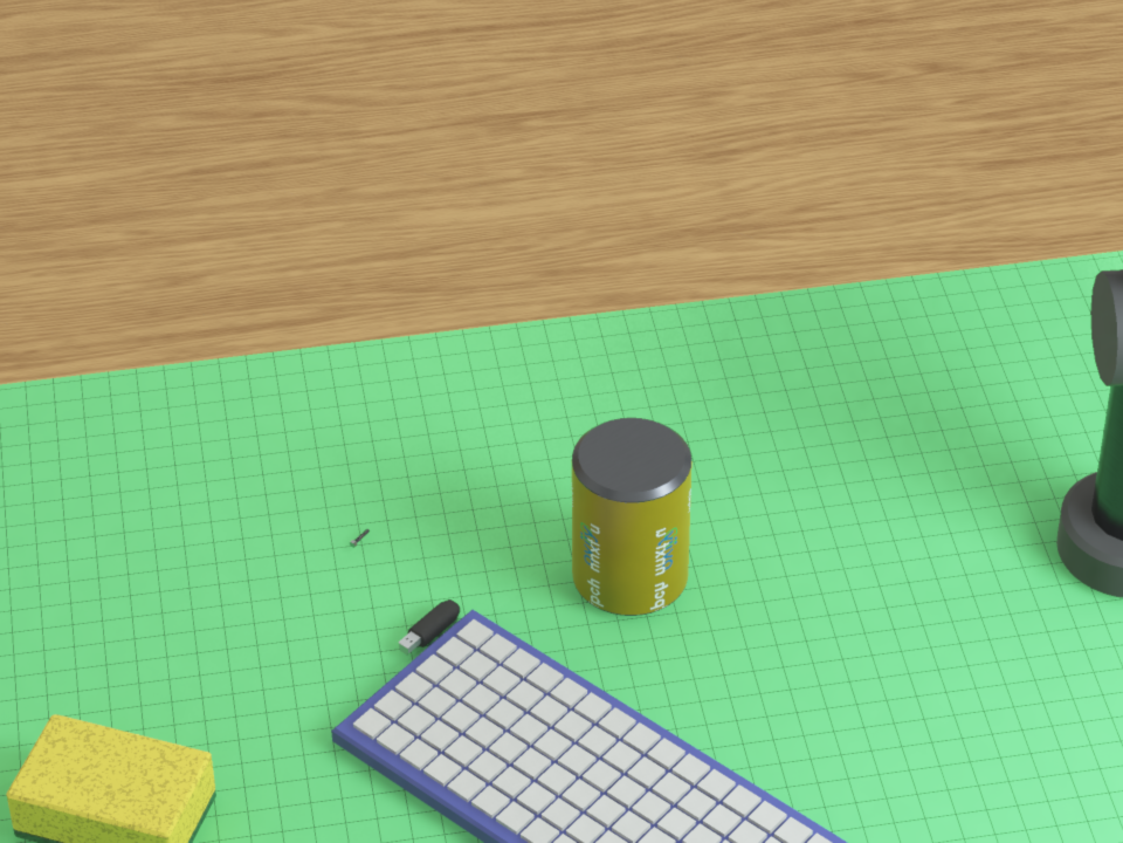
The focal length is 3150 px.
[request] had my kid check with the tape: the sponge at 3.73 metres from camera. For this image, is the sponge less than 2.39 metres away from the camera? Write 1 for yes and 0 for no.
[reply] 0
